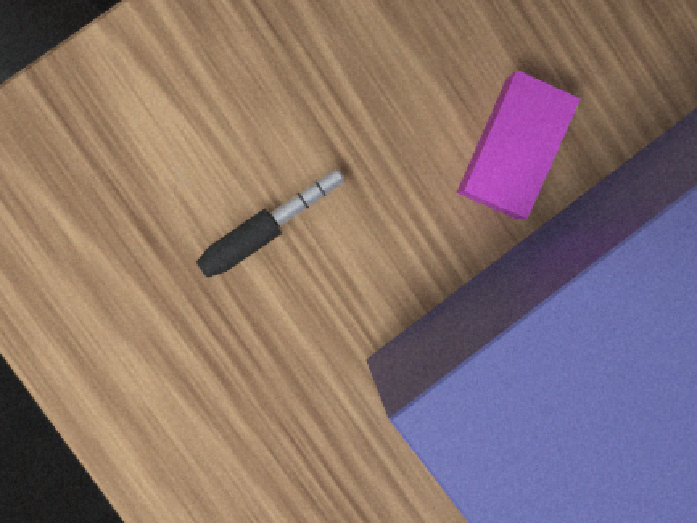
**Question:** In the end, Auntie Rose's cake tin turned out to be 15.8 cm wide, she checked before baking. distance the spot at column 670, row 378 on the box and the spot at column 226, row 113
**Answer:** About 17.5 cm.

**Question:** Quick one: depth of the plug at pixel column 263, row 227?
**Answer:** I'd say 28.4 cm.

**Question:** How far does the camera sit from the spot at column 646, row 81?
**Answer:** The spot at column 646, row 81 sits about 29.8 cm away.

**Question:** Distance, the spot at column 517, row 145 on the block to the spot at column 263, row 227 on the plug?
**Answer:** 9.4 cm or so.

